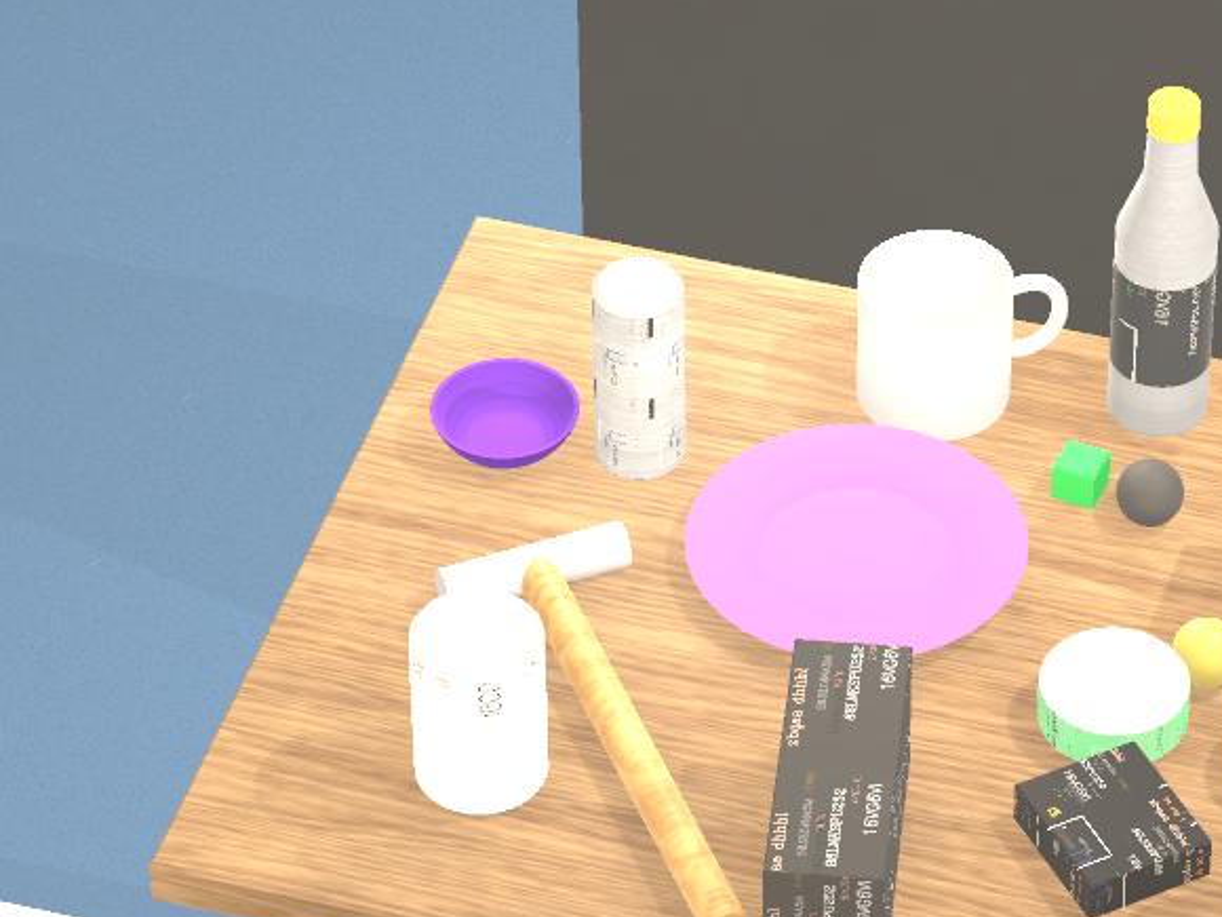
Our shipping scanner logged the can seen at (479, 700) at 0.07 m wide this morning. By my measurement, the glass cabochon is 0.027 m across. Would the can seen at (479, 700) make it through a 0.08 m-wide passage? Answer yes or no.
Yes.
